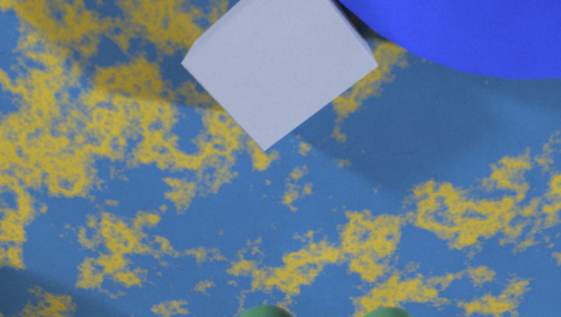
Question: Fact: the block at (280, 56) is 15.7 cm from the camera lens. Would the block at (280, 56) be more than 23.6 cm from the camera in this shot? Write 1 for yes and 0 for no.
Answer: 0

